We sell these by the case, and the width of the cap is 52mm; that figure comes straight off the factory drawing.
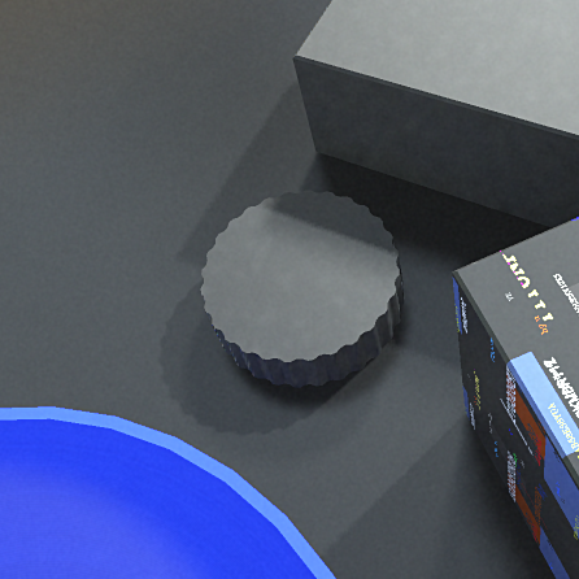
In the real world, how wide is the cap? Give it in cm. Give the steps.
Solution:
True size = 5.2 cm (given)
No estimate is needed, so the answer is 5.2 cm.
